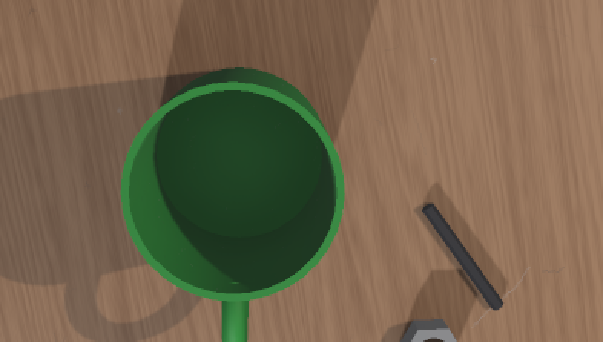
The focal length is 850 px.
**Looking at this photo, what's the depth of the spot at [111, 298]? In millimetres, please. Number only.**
415

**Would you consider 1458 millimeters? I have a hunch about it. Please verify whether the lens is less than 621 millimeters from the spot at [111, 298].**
Yes.

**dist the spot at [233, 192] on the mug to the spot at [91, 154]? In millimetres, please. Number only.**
70

